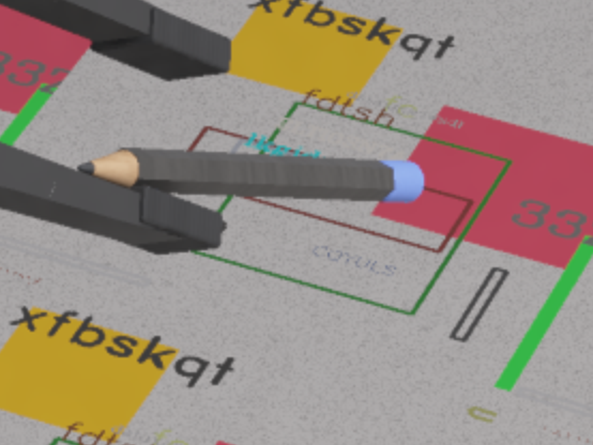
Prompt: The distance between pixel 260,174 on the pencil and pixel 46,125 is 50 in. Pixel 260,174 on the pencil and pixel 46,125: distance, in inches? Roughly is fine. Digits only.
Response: 50

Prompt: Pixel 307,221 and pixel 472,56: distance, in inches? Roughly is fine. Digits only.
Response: 5

